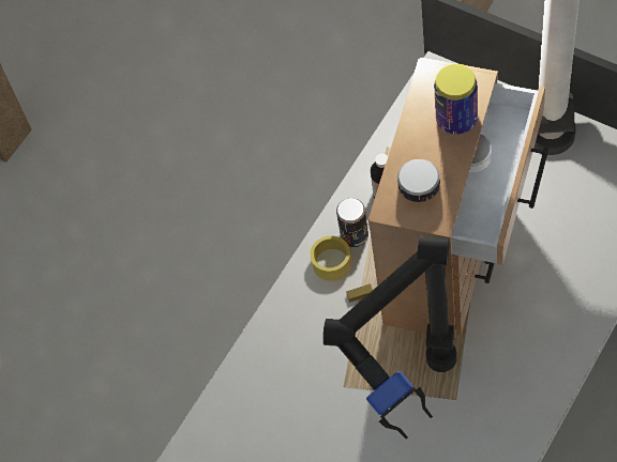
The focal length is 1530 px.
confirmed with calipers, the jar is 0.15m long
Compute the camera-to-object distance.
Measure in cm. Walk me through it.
Actual size = 15.0 cm (as stated)
Endpoints: (455, 64), (455, 133)
Size in pixels = 133 − 64 = 69 px
Depth = focal length × actual size / size in pixels = 1530 × 15.0 / 69 = 332.6 cm
